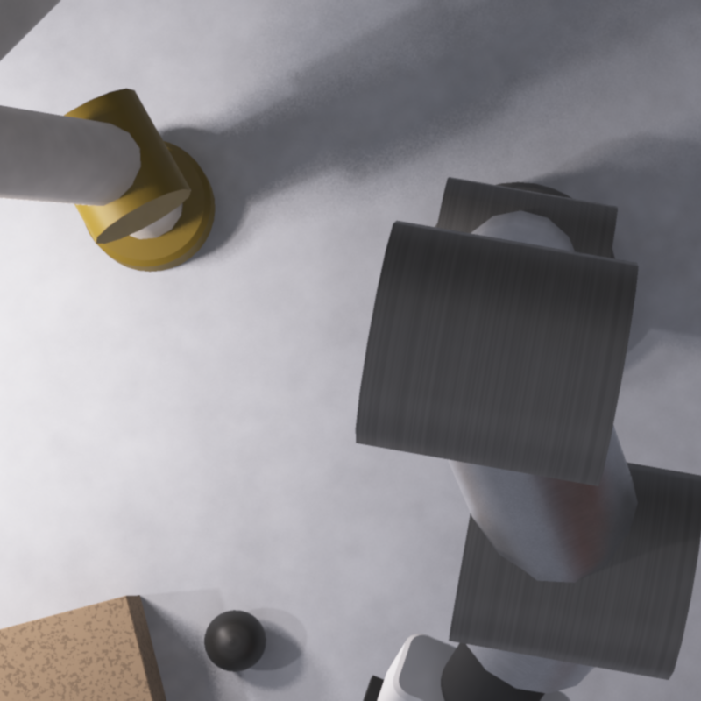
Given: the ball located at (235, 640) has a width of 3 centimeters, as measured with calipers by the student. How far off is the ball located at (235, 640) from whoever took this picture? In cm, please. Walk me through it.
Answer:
Real size ≈ 3.0 cm (your figure)
Endpoints: (204, 640), (265, 640)
Size in pixels = 265 - 204 = 61 px
Focal length ≈ 2470 px
Depth = focal length × real size / size in pixels = 2470 × 3.0 / 61 = 121.5 cm
